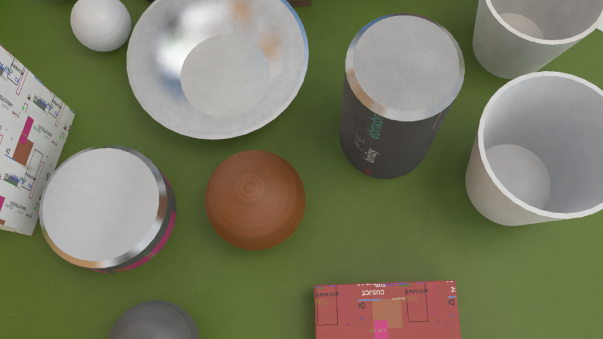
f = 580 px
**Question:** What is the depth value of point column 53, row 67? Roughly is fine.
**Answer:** 46 centimeters

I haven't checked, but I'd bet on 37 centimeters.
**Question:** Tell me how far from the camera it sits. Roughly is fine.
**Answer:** 46 centimeters

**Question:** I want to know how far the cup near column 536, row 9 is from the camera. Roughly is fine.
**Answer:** 44 centimeters

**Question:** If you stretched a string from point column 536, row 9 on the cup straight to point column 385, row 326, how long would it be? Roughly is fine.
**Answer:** 27 centimeters

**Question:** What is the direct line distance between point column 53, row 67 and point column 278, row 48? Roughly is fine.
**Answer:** 18 centimeters

